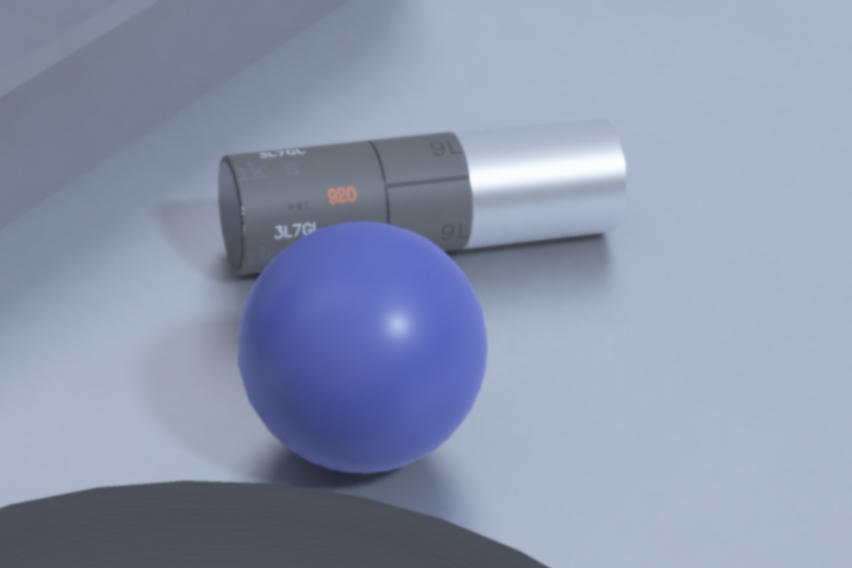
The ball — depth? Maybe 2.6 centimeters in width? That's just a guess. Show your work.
Actual size ≈ 3.9 cm
Edges: (238, 346), (487, 346)
Size in pixels = 487 - 238 = 249 px
Focal length ≈ 2740 px
Depth = focal length × actual size / size in pixels = 2740 × 3.9 / 249 = 42.9 cm
